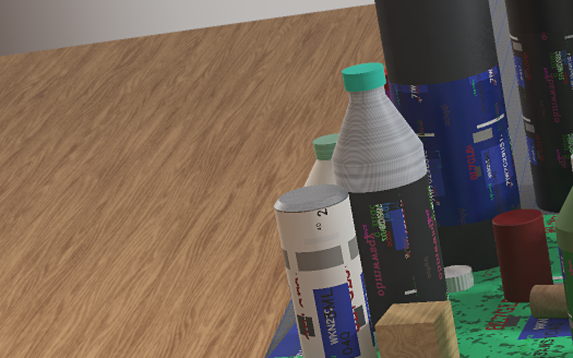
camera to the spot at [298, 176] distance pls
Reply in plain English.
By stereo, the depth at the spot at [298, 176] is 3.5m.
The distance between the lens and the spot at [298, 176] is 3.5m.
